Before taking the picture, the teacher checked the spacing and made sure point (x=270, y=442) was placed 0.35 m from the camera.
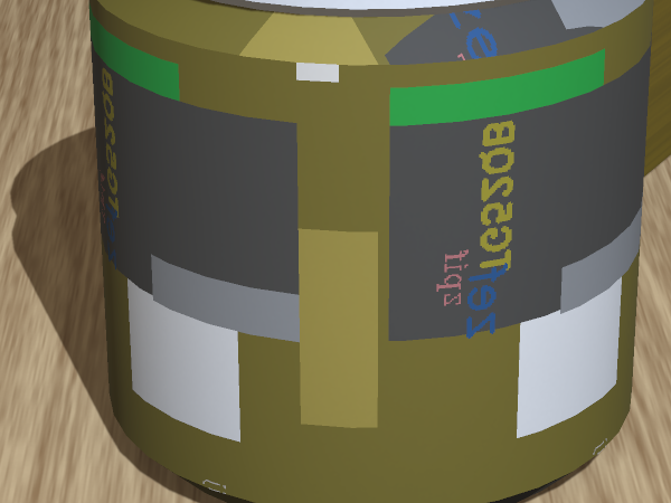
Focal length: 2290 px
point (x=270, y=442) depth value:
0.35 m.
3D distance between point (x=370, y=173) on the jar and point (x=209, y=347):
0.041 m.
